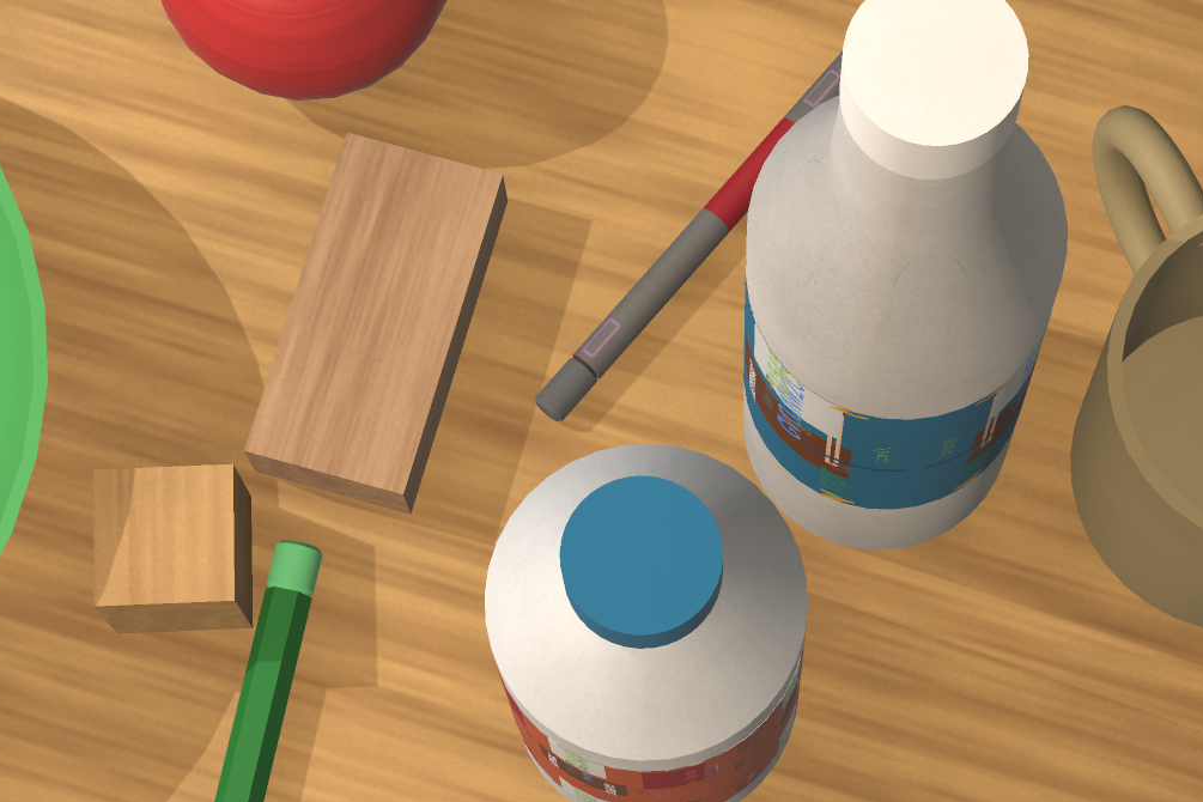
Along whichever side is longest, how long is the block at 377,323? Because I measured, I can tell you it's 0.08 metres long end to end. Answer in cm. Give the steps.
Physical span = 8.0 cm, as given
No estimate is needed, so the answer is 8.0 cm.
